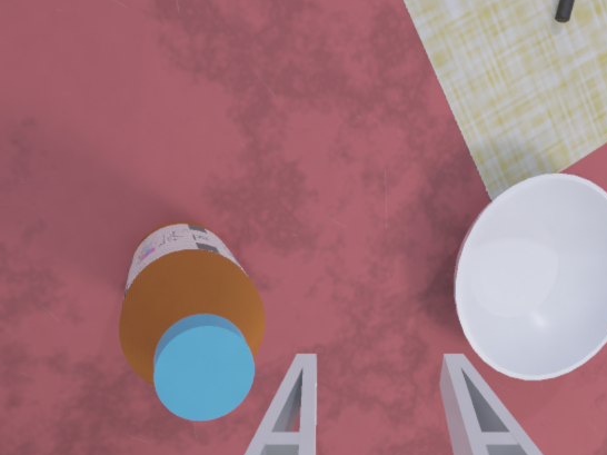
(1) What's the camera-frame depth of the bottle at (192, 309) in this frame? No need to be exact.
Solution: 0.19 m
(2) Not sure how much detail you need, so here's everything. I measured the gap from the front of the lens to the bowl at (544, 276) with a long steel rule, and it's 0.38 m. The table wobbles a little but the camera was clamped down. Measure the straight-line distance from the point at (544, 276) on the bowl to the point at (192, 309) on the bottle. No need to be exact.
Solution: 0.28 m
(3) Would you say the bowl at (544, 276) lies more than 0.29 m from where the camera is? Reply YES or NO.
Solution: YES
